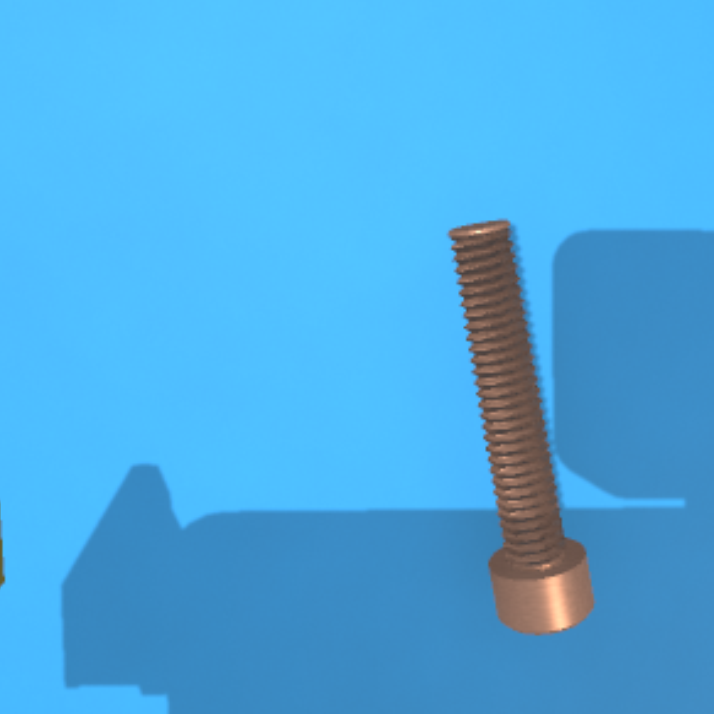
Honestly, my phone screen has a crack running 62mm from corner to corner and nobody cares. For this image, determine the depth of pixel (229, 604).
207mm.

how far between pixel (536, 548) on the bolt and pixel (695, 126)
85mm.

